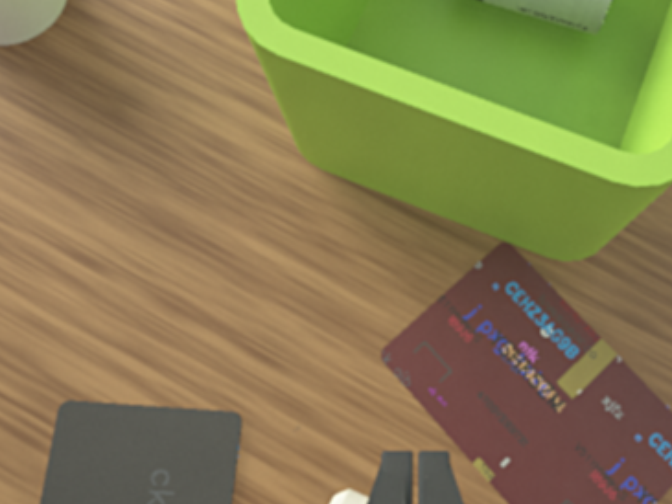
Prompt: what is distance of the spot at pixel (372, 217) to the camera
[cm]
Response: 22.2 cm.

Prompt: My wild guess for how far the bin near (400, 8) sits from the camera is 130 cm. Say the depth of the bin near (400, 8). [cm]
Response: Close to 23.5 cm.

